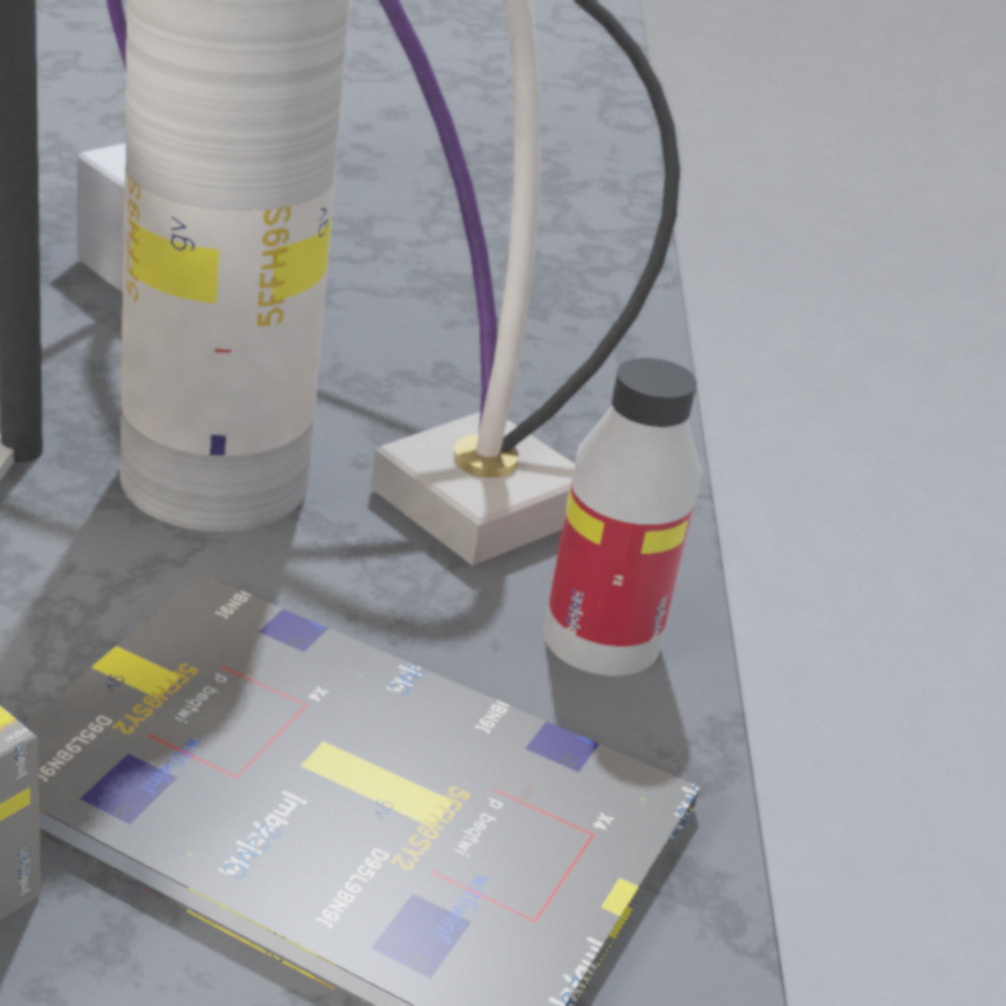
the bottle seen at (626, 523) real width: 47 millimeters
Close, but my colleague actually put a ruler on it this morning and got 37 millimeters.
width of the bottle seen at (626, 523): 37 millimeters
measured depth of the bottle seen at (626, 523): 521 millimeters
